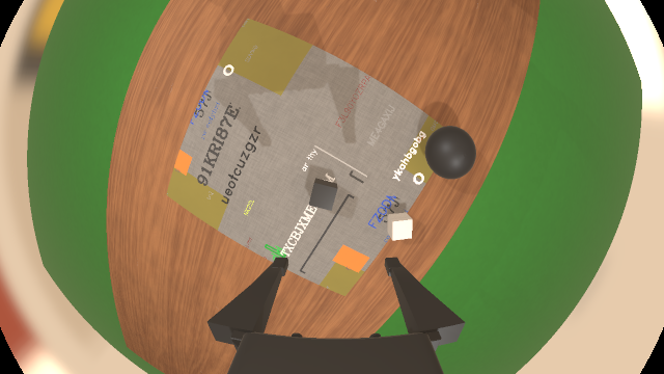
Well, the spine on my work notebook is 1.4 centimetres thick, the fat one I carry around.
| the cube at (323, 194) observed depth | 26.6 centimetres |
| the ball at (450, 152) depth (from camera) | 22.2 centimetres |
